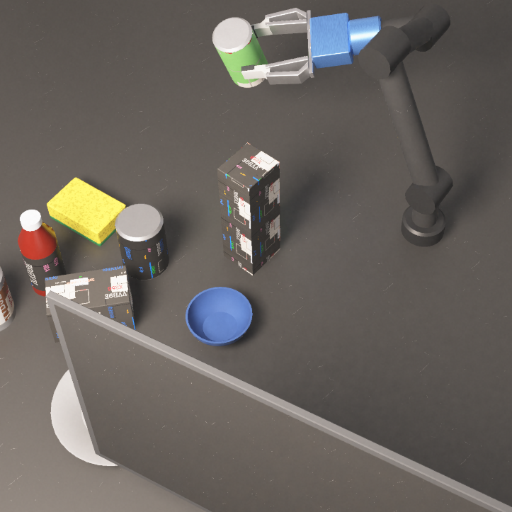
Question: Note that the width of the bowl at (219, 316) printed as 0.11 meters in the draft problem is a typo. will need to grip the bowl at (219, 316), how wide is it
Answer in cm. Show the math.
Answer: Depth ≈ 151.3 cm
Edges: (185, 316), (251, 316)
Apparent size = 251 - 185 = 66 px
Focal length ≈ 990 px
Real size = depth · apparent size / focal length = 151.3 · 66 / 990 = 10.1 cm
